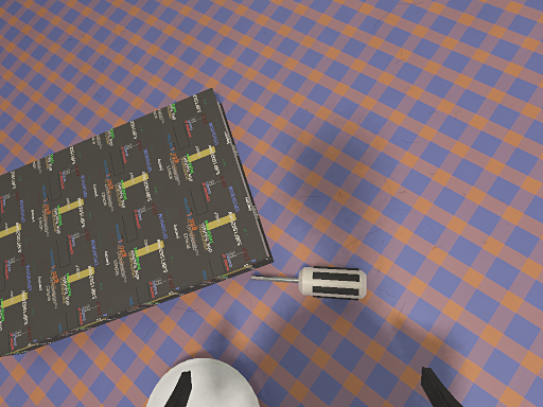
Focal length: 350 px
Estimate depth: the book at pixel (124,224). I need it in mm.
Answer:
Depth: 278 mm.
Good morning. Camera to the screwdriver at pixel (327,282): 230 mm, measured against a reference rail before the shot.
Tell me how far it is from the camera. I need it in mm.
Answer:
230 mm from the camera.
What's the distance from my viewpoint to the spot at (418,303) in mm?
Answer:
234 mm.
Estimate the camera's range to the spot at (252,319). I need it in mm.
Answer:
Depth: 252 mm.
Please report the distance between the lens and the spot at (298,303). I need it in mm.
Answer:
The depth is 249 mm.
